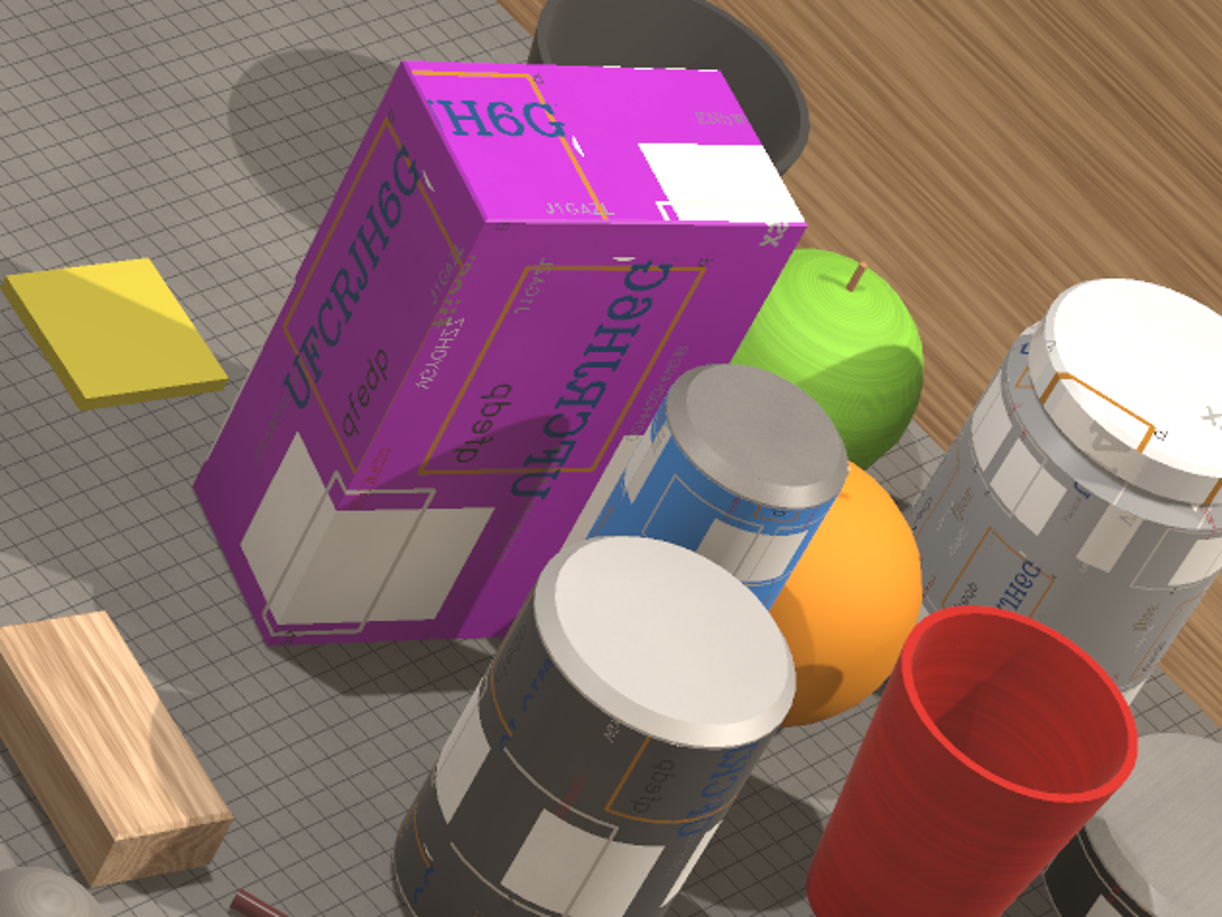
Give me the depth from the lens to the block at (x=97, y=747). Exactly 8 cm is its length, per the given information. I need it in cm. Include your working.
Physical size = 8.0 cm (as stated)
Opposite edges: (24, 623), (173, 870)
Size in the image = √((173 - 24)² + (870 - 623)²) = 288 px
Focal length ≈ 5620 px
Depth = focal length × physical size / size in the image = 5620 × 8.0 / 288 = 156.1 cm
